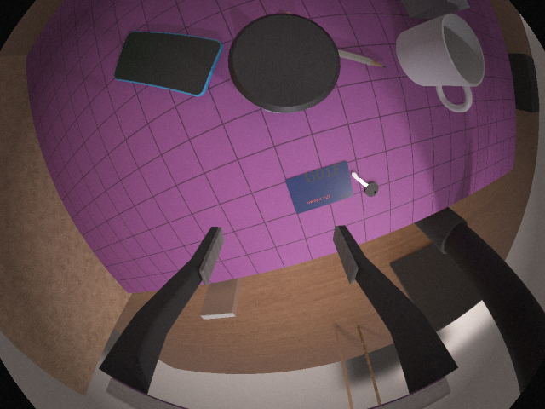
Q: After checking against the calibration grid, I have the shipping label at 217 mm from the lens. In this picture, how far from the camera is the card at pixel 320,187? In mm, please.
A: 253 mm
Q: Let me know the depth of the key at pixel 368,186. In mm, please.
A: 250 mm
